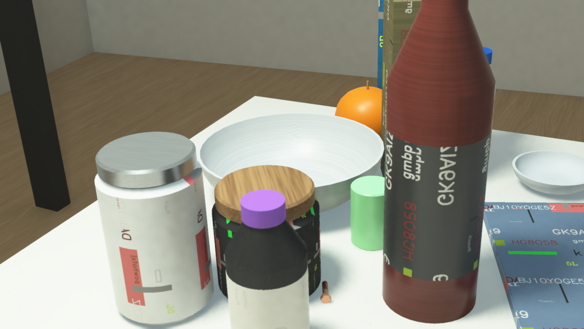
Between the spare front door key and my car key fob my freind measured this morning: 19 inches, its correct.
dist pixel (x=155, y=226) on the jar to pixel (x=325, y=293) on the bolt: 6 inches
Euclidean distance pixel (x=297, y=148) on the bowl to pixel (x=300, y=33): 120.4 inches
